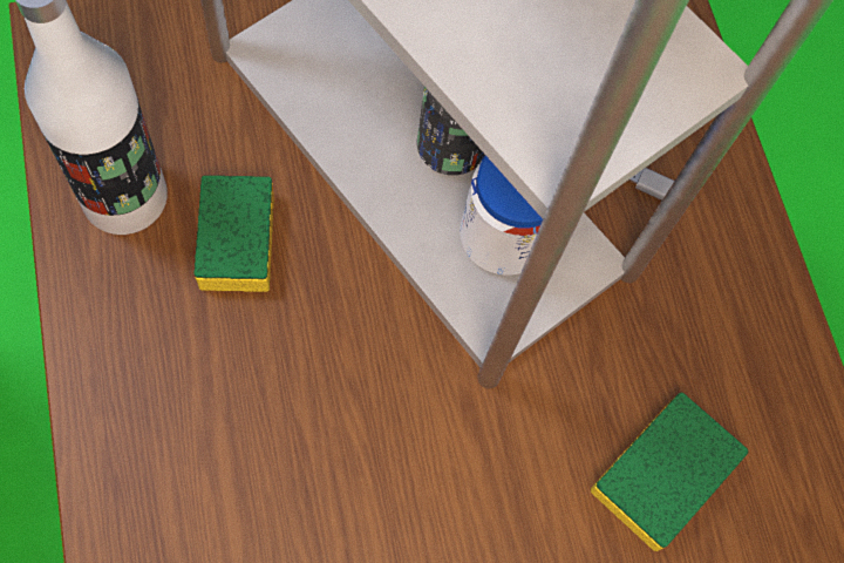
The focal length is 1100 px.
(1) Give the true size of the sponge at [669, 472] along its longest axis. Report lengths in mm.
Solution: approximately 110 millimetres
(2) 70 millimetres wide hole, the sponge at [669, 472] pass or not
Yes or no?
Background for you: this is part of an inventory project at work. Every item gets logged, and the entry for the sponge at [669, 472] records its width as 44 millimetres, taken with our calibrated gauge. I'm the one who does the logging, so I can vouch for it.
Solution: yes
